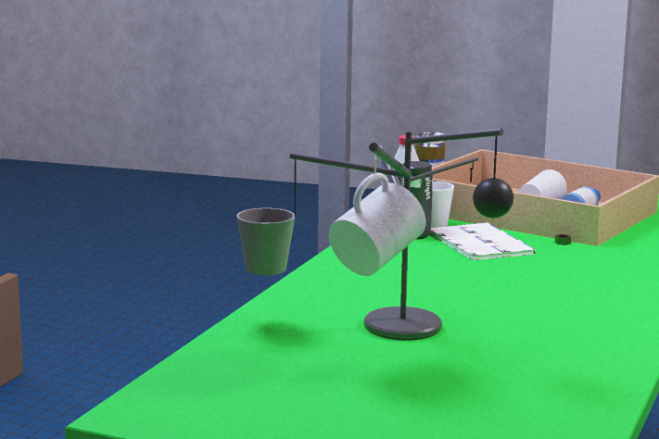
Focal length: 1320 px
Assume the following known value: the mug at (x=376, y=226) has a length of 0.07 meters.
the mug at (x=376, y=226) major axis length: 0.07 meters
